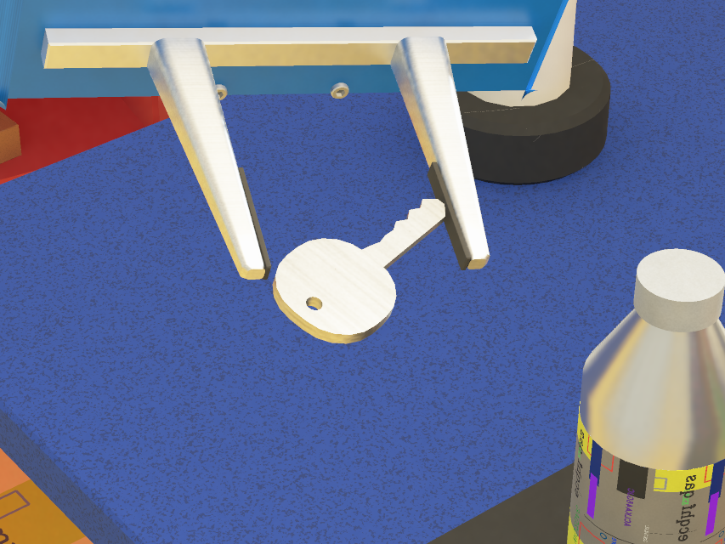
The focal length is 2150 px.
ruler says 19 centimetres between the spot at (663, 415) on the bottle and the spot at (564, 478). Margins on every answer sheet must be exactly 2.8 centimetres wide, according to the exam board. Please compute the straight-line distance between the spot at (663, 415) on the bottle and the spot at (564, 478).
19 centimetres
